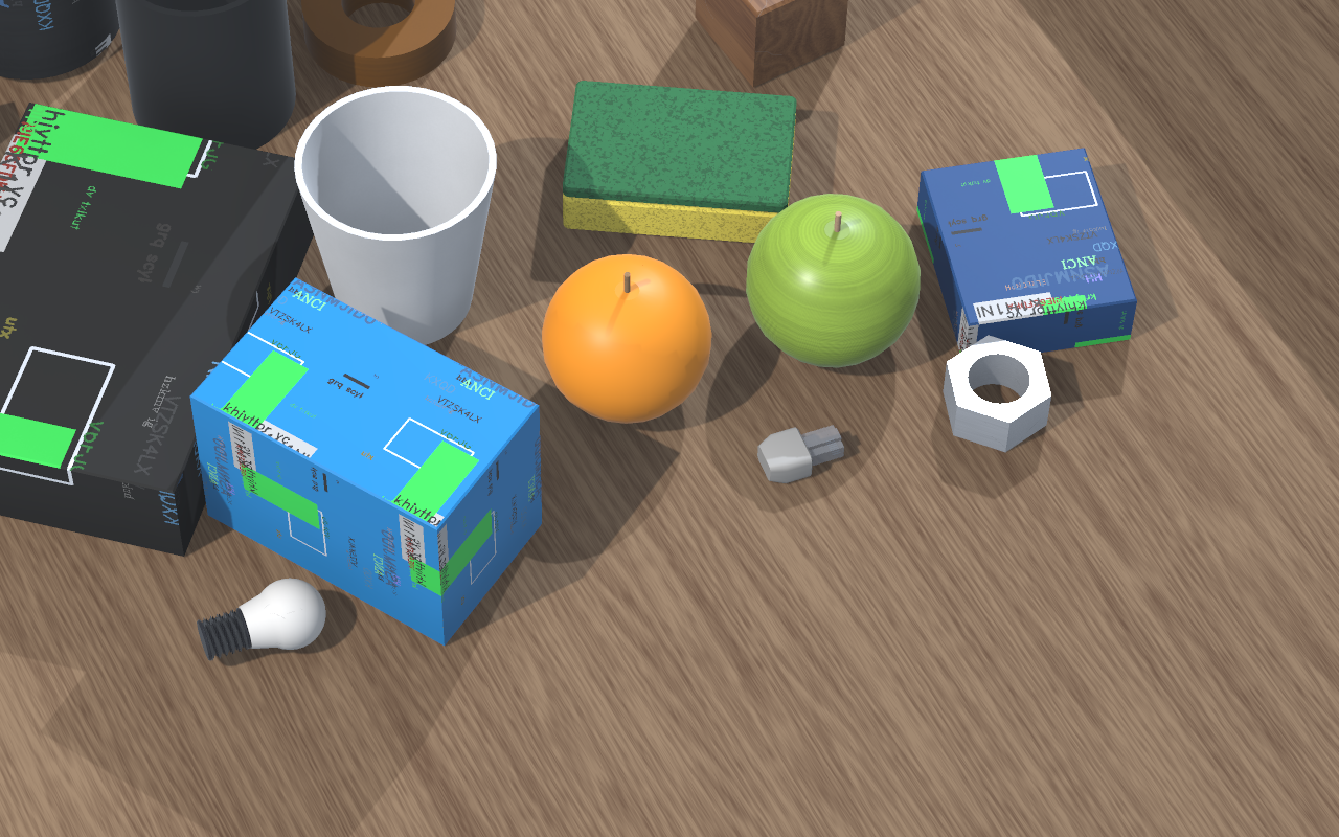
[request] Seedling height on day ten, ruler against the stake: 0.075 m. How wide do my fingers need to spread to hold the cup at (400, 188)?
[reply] Around 0.07 m, I'd say.
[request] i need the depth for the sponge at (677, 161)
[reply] That's 1.54 m.
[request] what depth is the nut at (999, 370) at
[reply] Estimated at 1.5 m.
